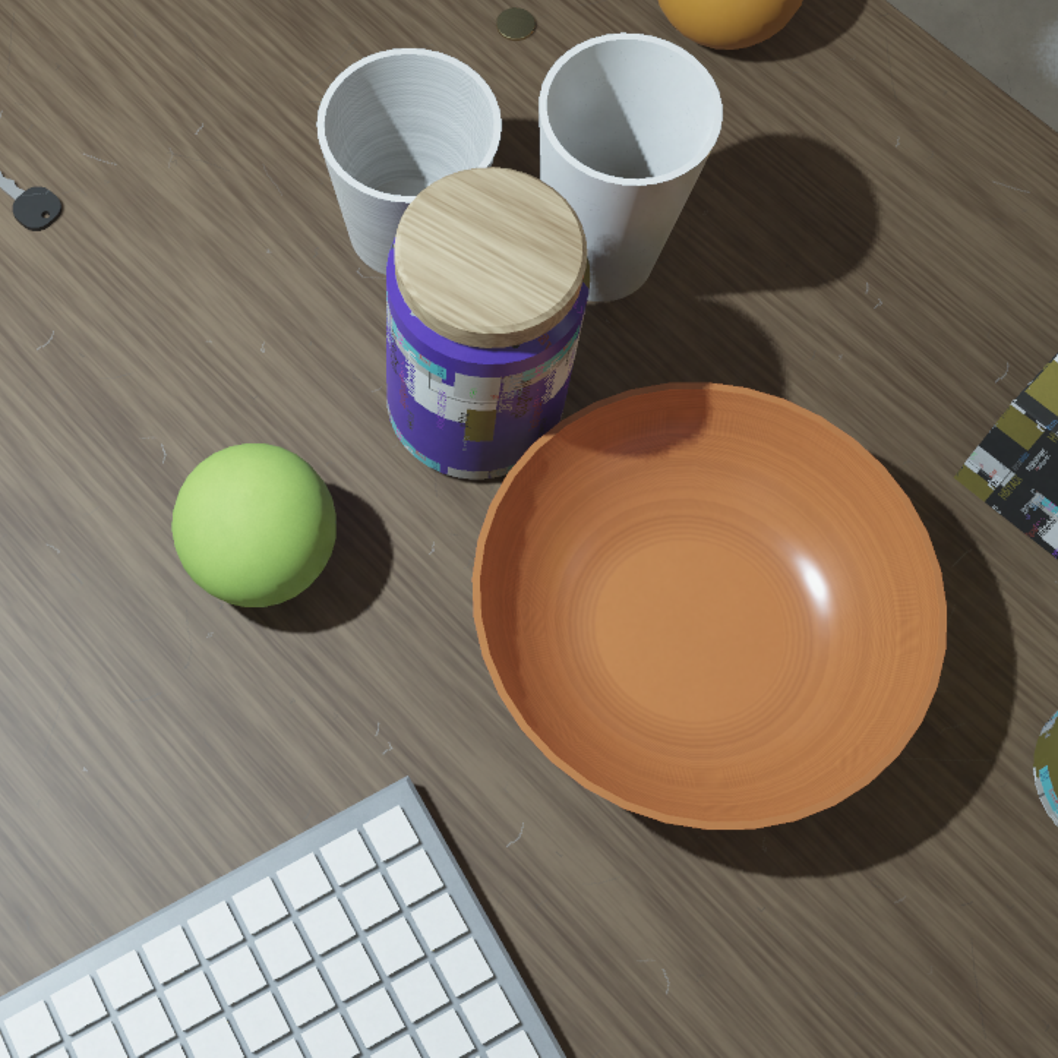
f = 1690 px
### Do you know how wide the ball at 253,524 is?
The physical width of the ball at 253,524 comes out to 65 mm.

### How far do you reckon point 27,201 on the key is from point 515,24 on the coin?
The straight-line distance between point 27,201 on the key and point 515,24 on the coin is 251 mm.

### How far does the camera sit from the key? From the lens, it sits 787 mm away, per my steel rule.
The distance between the lens and the key is 787 mm.

